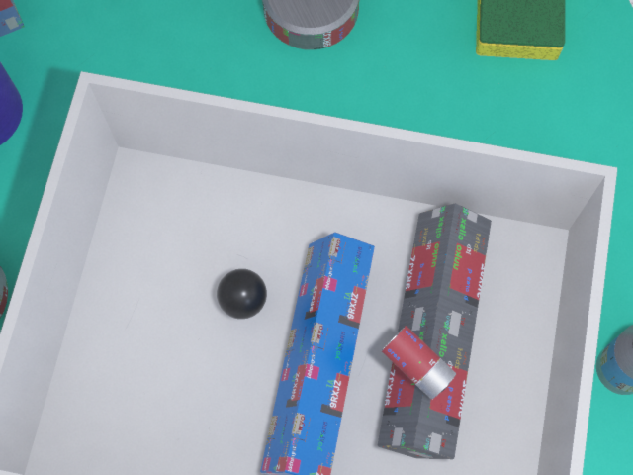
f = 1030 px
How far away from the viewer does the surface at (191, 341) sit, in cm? 81.9 cm
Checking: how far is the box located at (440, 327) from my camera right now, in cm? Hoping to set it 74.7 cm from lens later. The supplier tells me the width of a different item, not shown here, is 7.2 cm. 76.6 cm
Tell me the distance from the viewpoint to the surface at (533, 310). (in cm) 82.6 cm
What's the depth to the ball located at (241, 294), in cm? 79.2 cm
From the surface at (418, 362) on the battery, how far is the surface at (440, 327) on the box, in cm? 4.9 cm
